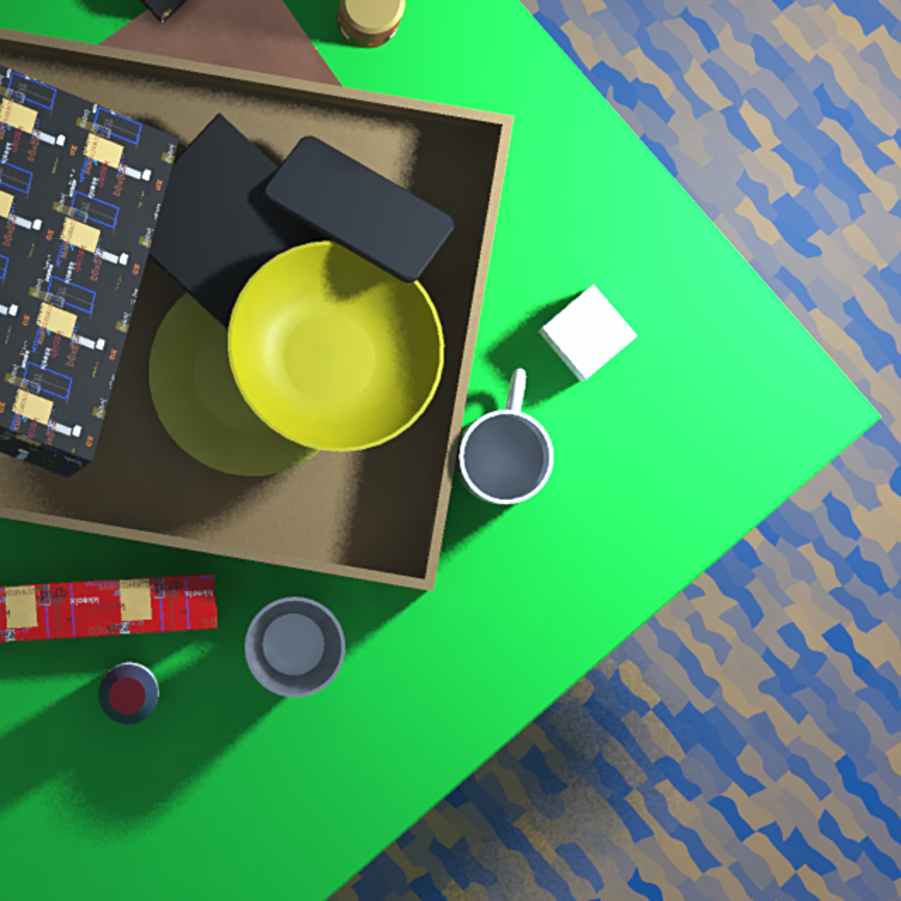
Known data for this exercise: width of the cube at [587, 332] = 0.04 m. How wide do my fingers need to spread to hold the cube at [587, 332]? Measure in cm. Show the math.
Actual span ≈ 4.0 cm (your figure)
No estimate is needed, so the answer is 4.0 cm.
